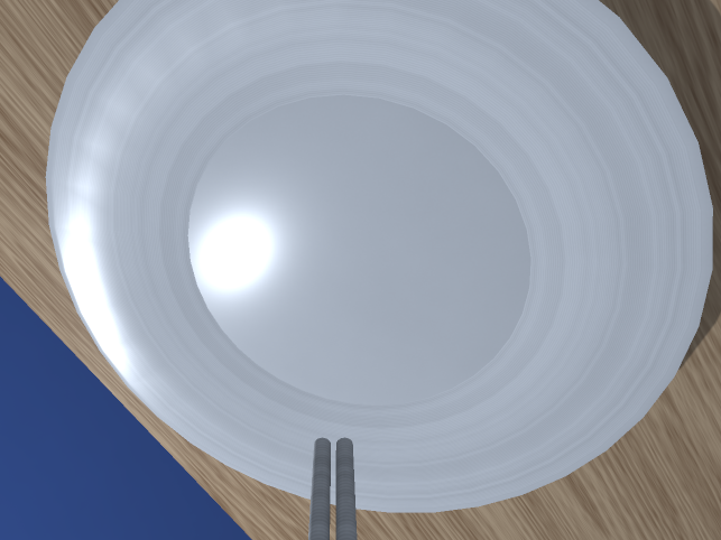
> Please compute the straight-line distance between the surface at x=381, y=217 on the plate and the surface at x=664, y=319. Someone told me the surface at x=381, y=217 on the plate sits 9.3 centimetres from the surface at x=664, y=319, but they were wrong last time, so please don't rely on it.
around 11.1 centimetres
